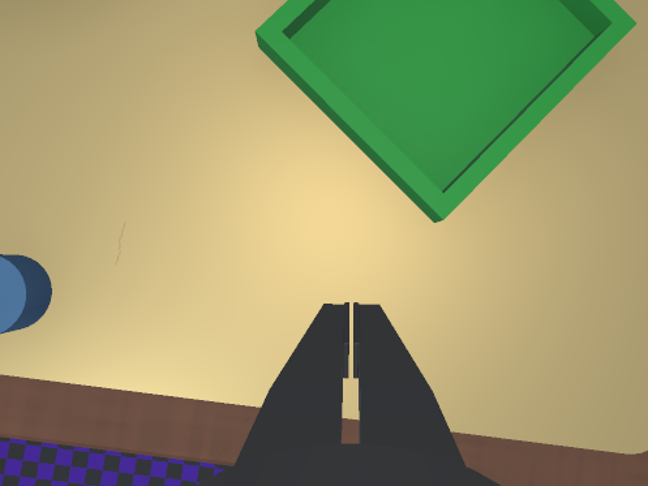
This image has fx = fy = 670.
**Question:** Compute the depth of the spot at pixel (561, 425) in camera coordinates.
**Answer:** 27.3 centimeters

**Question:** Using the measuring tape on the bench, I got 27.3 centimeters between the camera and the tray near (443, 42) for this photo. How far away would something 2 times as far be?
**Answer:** 54.6 centimeters

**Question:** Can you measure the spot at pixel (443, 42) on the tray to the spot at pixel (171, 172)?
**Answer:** 12.4 centimeters

